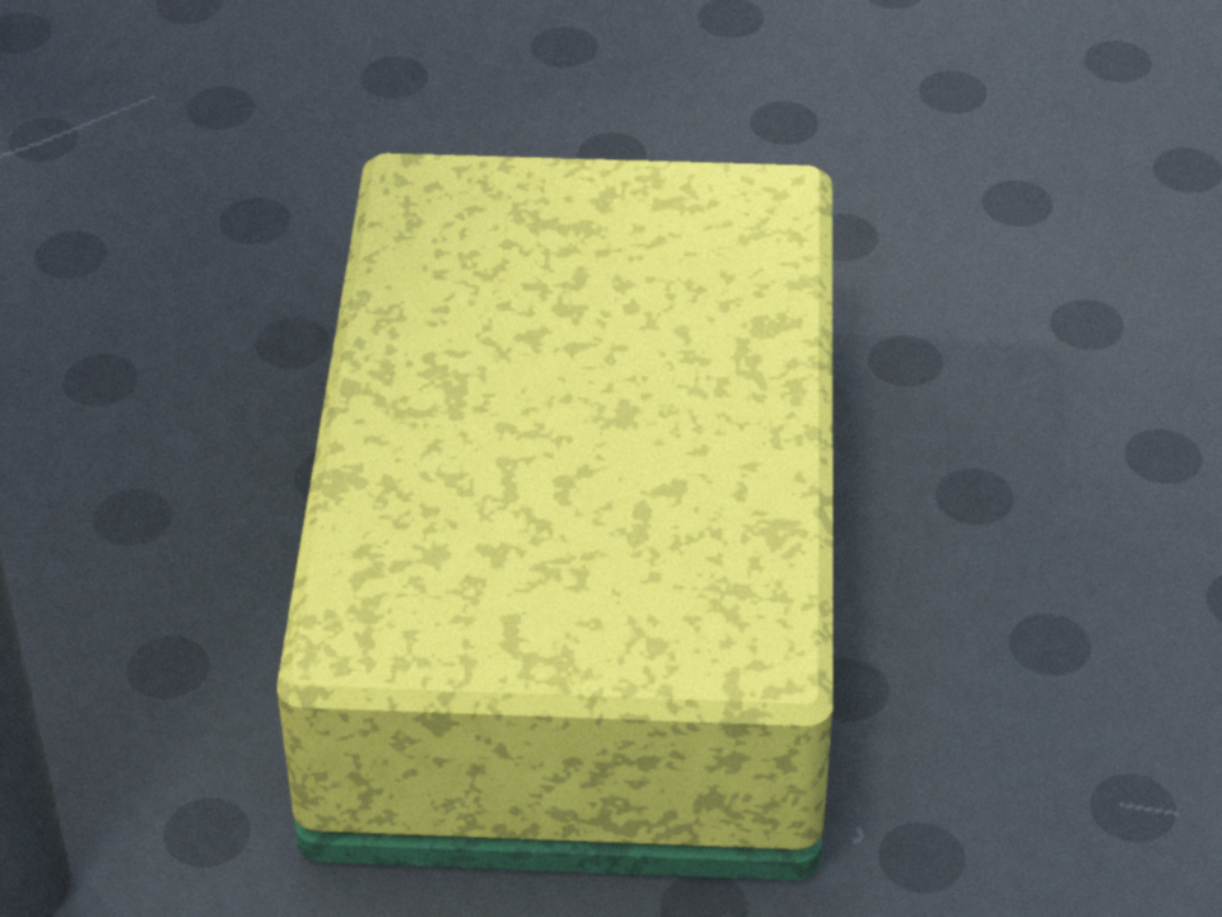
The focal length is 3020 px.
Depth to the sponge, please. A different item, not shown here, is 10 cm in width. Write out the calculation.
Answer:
True span: about 7.1 cm
Edges: (307, 508), (831, 524)
Span in the image = sqrt((831 - 307)^2 + (524 - 508)^2) = 524 px
Depth = focal length * true span / span in the image = 3020 * 7.1 / 524 = 40.9 cm
